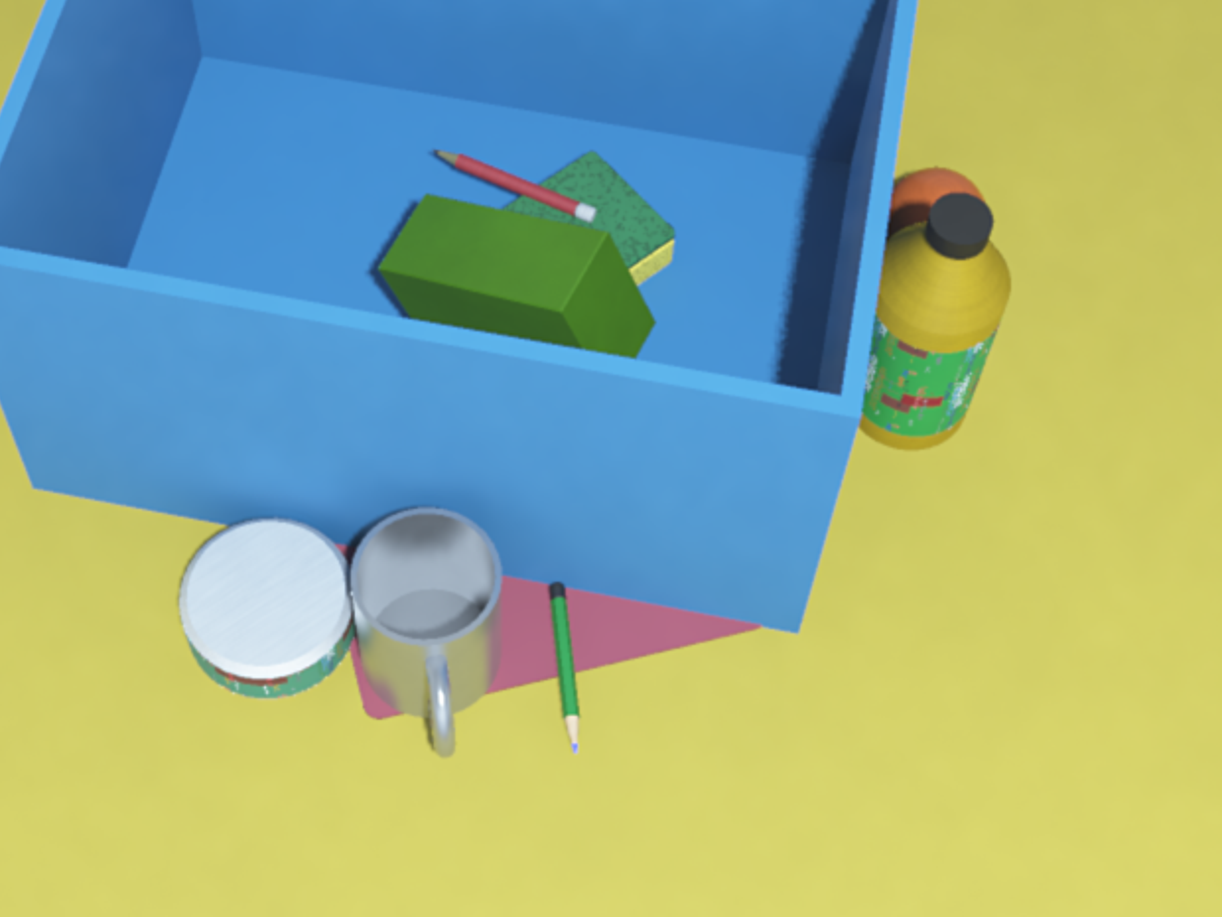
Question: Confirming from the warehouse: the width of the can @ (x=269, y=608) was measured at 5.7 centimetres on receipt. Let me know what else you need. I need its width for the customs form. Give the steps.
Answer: Physical span ≈ 5.7 cm (as stated)
So the width is 5.7 cm.
